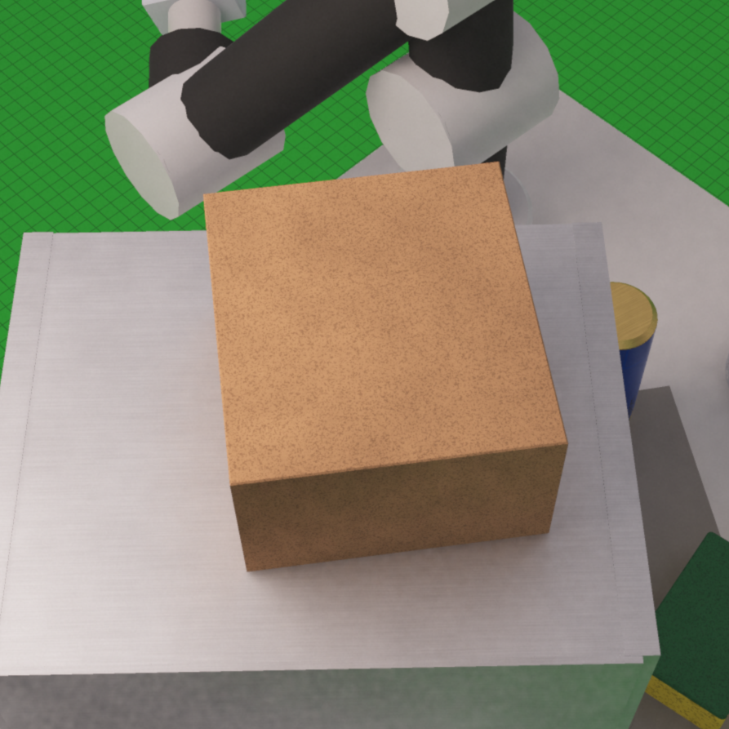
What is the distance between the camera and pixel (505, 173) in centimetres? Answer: 109.3
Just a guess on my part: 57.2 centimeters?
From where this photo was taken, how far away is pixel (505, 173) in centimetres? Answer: 109.3
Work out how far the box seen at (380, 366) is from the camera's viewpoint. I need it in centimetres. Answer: 63.3
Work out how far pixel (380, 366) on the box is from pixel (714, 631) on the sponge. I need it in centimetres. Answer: 36.7
